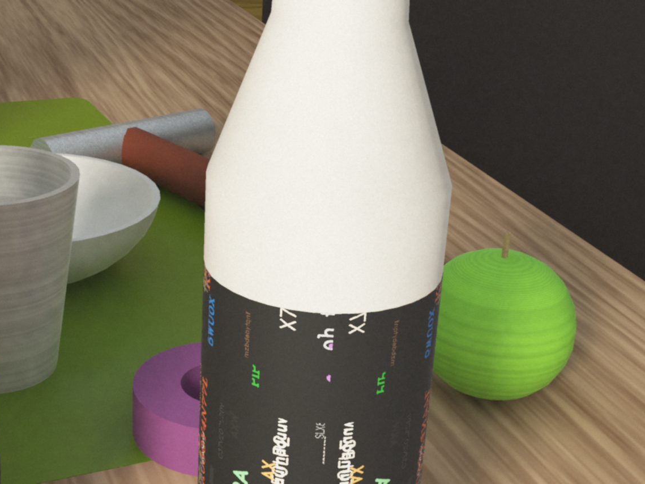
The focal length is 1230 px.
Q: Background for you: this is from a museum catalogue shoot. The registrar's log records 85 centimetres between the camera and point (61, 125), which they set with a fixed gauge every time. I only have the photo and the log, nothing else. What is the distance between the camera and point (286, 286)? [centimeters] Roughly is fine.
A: The depth is 31 centimetres.
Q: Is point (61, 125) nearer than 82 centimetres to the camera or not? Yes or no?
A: No.
